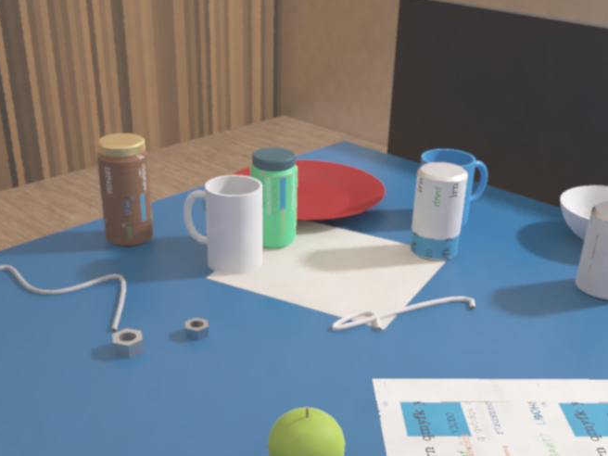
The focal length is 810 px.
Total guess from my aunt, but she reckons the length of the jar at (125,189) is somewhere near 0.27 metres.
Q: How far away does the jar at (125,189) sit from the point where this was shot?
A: About 1.1 metres
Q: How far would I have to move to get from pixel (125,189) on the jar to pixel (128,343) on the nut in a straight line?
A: About 0.29 metres
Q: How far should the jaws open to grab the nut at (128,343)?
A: About 0.03 metres
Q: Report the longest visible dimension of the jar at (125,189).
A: About 0.15 metres
